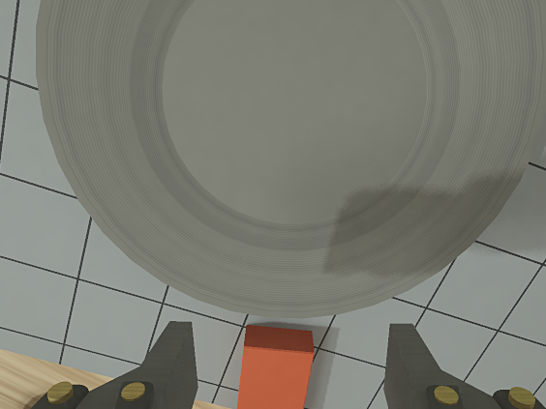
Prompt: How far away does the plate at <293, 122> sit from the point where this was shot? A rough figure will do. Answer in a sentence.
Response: The camera is separated from the plate at <293, 122> by 15 centimeters.

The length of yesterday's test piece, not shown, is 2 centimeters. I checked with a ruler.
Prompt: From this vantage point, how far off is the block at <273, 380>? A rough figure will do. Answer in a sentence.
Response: The camera sees the block at <273, 380> at a depth of 18 centimeters.

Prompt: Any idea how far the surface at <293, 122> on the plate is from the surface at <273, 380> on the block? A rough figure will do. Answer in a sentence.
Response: The surface at <293, 122> on the plate and the surface at <273, 380> on the block are 11 centimeters apart.

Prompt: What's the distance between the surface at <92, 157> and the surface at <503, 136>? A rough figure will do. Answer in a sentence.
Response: Taking depth into account, the surface at <92, 157> and the surface at <503, 136> are 14 centimeters apart.

